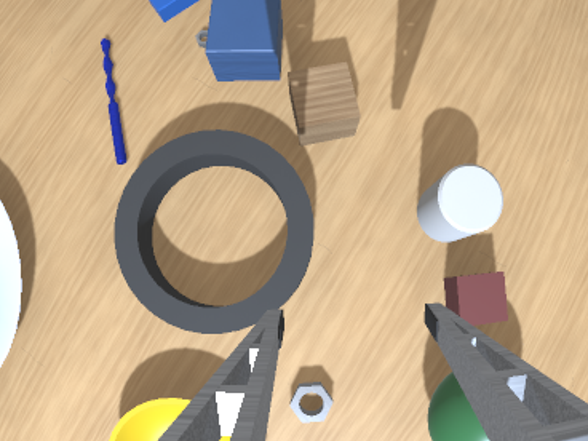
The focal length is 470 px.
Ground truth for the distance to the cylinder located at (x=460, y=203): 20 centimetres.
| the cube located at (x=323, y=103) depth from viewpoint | 22.4 centimetres |
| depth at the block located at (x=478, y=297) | 21.5 centimetres |
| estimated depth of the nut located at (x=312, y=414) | 22.5 centimetres |
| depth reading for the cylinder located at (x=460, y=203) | 20 centimetres |
